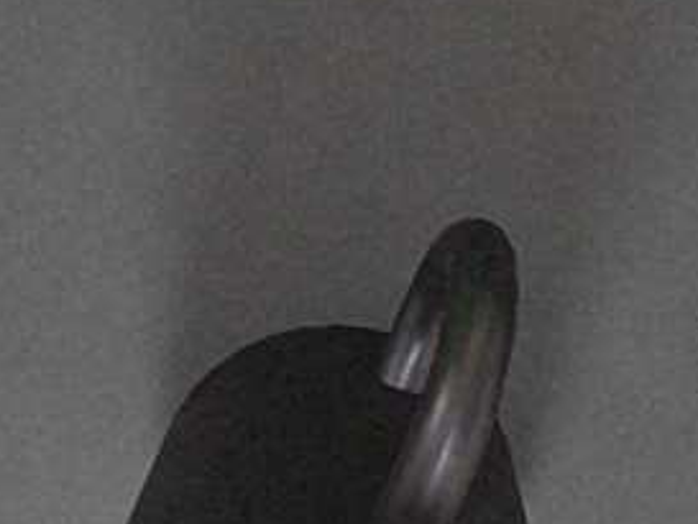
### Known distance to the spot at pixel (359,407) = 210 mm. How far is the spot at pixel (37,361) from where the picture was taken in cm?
25.8 cm

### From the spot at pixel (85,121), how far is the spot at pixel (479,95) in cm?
7.4 cm

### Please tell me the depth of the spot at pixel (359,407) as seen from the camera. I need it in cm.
21 cm

